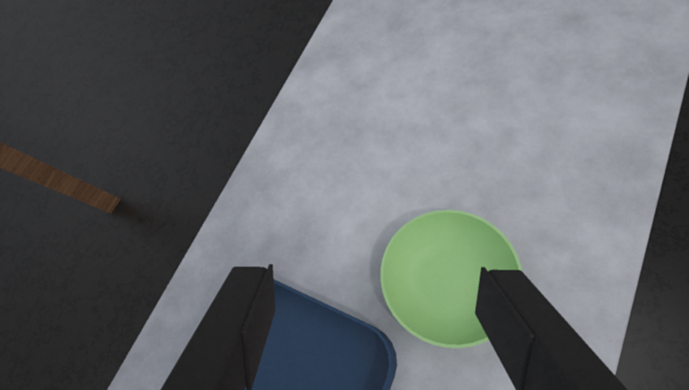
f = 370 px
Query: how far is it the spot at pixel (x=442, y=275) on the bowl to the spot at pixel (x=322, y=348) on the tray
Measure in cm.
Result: Around 16 cm.
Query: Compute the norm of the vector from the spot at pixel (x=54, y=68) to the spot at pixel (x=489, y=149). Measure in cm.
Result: About 239 cm.
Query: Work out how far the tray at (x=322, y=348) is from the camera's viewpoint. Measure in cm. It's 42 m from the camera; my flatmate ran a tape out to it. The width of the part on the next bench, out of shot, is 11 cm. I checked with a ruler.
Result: About 42 cm, going by the photo. Is 42 m a typo?
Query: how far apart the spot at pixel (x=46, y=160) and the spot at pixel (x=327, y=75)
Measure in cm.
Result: Roughly 177 cm in a straight line.
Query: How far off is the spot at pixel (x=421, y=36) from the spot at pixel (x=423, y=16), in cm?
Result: roughly 4 cm
